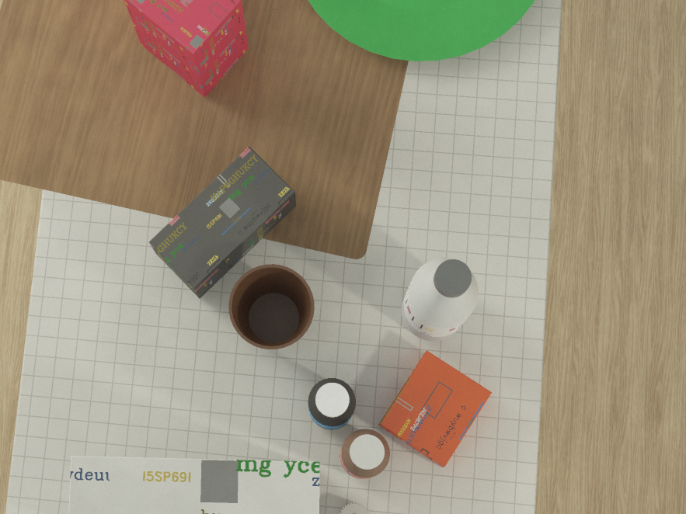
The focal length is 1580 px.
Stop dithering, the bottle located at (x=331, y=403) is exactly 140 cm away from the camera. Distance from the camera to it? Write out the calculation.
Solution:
Distance from the camera = 140.0 cm (your figure)
There's nothing to calculate: the depth is 140.0 cm.
